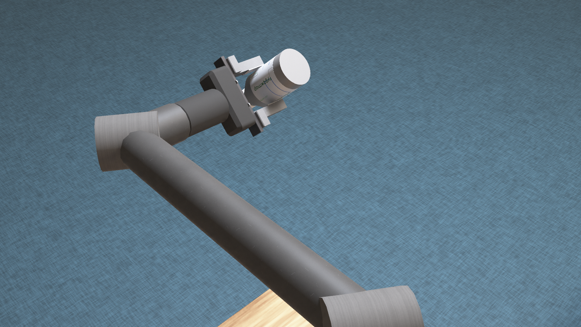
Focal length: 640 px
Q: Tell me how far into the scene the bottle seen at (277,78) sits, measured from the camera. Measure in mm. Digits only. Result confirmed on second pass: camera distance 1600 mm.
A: 1600
